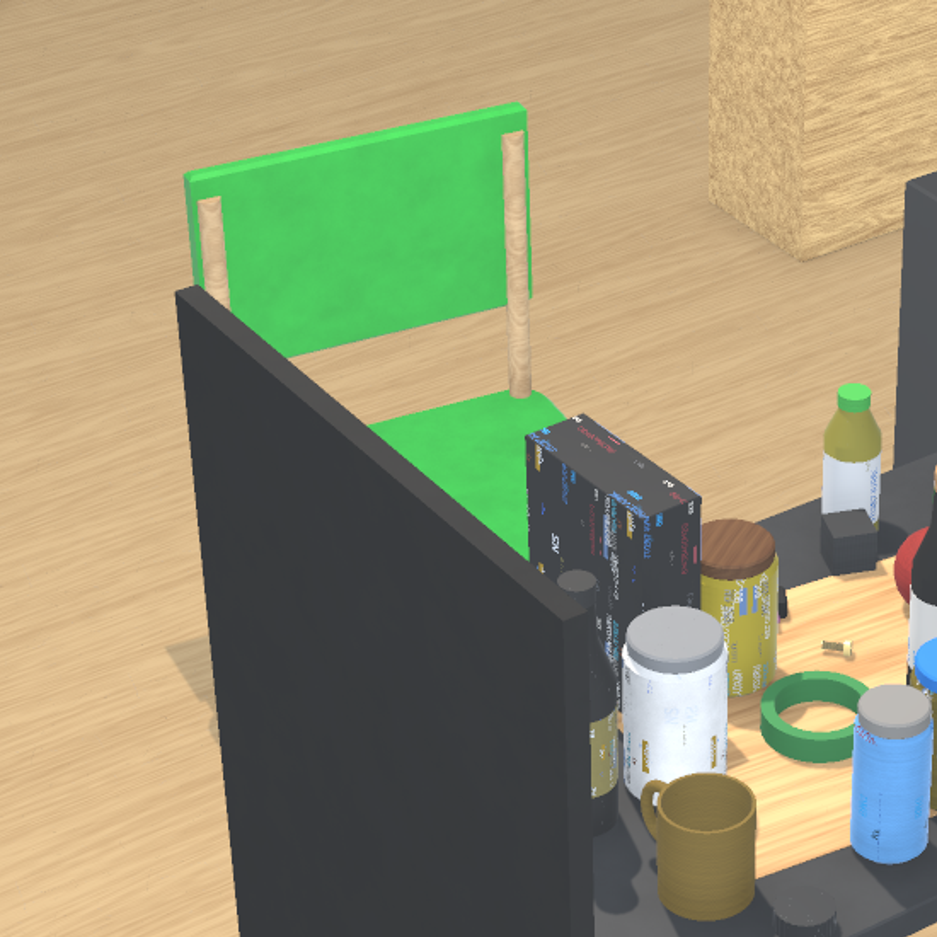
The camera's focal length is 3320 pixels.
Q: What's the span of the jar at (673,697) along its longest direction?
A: approx. 14 centimeters
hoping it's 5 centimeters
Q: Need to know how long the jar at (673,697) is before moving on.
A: approx. 14 centimeters
